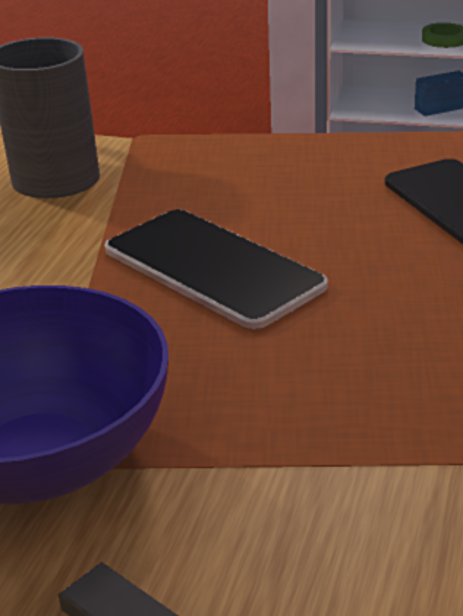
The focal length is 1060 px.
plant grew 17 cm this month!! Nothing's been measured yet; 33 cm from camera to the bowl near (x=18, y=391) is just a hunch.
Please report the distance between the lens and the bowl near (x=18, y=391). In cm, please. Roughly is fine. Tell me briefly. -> Depth: 63 cm.
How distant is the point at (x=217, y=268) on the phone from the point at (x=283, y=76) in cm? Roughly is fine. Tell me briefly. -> About 199 cm.
